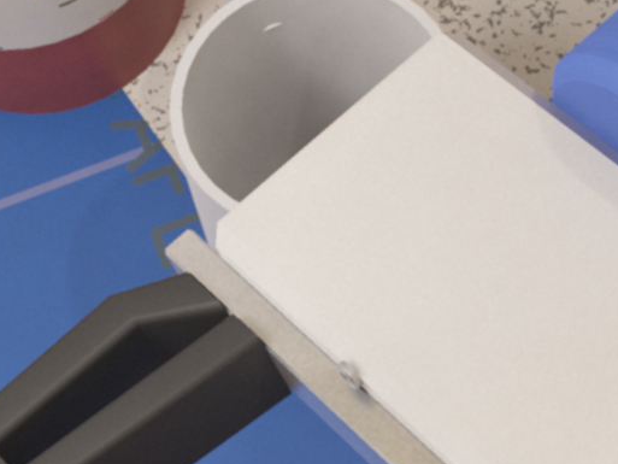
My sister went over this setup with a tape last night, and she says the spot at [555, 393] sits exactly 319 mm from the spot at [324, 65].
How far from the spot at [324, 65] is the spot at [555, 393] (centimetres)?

31.9 cm

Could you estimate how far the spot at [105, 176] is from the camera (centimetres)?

Roughly 72.8 cm

